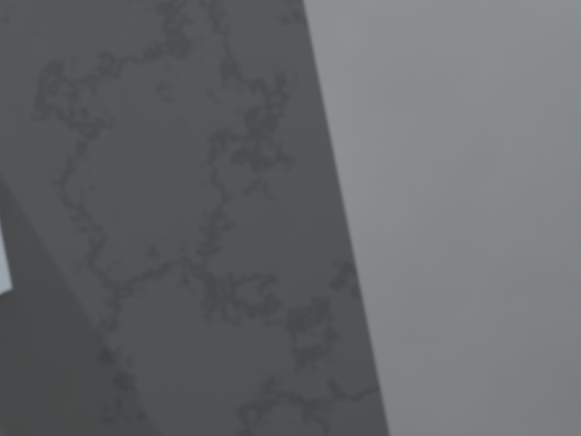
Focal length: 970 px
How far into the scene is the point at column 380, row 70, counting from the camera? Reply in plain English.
The distance from the camera to the point at column 380, row 70 is 47.5cm.
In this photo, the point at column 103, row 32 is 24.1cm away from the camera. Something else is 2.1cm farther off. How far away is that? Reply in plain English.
That comes to 26.2cm.
